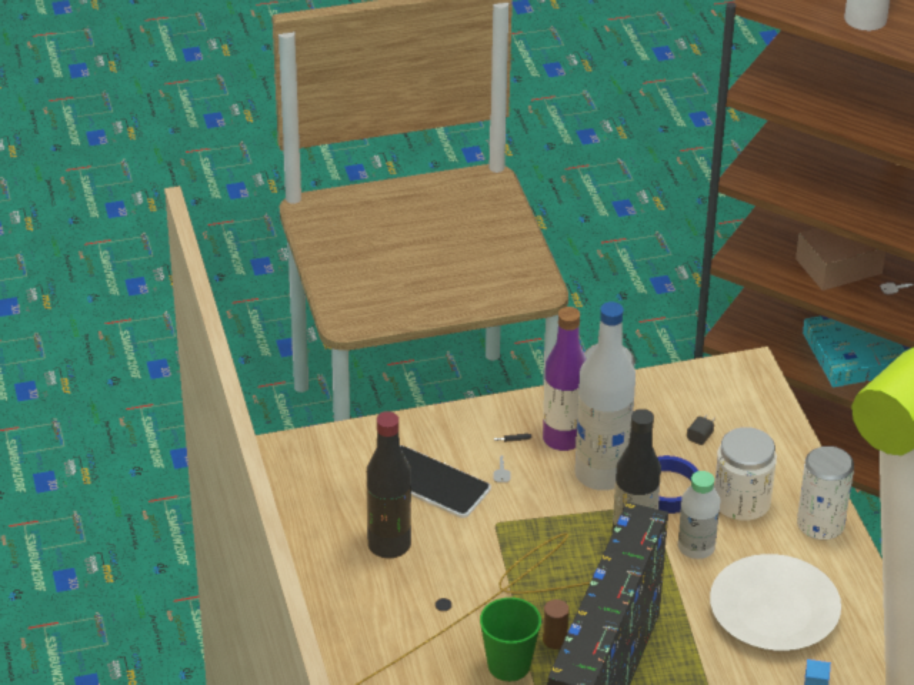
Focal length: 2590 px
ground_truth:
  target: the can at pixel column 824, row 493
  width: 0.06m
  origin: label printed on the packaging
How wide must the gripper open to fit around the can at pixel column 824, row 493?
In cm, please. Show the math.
Real span ≈ 6.0 cm (your figure)
There's nothing to calculate: the width is 6.0 cm.
